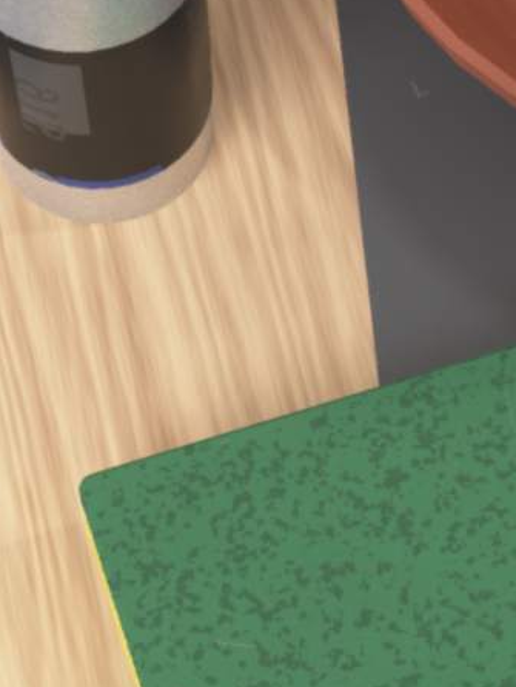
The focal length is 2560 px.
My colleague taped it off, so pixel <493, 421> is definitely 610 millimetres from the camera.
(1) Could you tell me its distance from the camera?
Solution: That's given as 610 millimetres.
